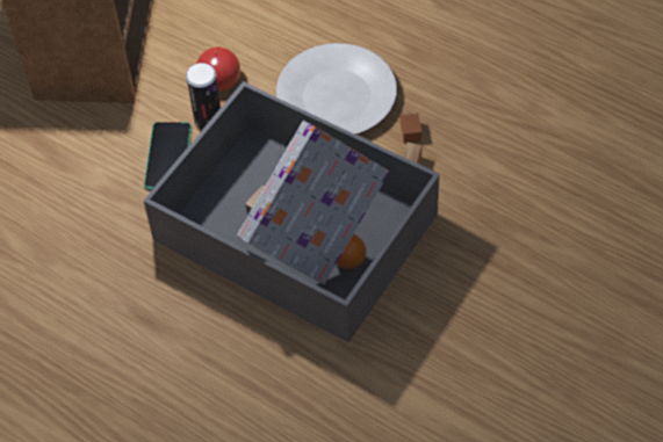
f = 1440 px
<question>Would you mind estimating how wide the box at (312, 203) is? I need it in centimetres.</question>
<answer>17 centimeters.</answer>
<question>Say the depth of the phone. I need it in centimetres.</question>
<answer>261 centimeters.</answer>
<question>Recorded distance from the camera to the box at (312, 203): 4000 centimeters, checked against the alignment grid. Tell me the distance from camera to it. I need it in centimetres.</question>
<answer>That 4000 centimeters doesn't fit this picture. I'd estimate 235 centimeters.</answer>
